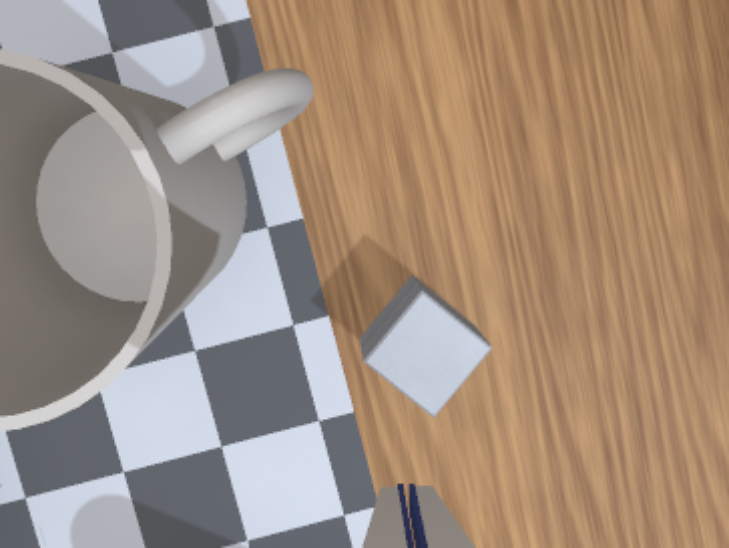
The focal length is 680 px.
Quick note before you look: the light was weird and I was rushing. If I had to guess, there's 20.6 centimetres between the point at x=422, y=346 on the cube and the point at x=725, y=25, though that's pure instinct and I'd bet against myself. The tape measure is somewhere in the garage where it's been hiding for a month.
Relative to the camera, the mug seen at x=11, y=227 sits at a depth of 22.4 centimetres.
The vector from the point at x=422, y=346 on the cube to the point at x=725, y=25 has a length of 16.4 centimetres.
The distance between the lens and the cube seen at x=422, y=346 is 23 centimetres.
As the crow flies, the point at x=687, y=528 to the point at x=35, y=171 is 27.9 centimetres.
